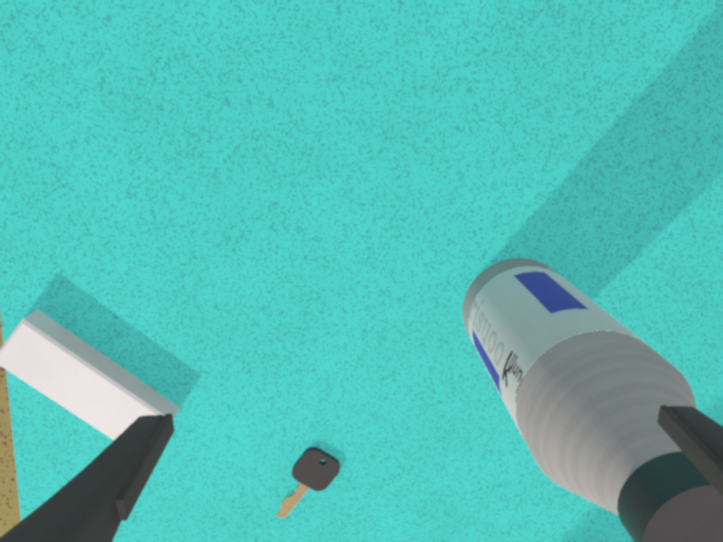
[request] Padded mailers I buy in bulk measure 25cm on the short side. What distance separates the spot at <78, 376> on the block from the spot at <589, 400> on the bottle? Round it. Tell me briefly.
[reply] About 24cm.
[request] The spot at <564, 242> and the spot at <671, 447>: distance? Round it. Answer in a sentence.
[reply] They're about 14cm apart.
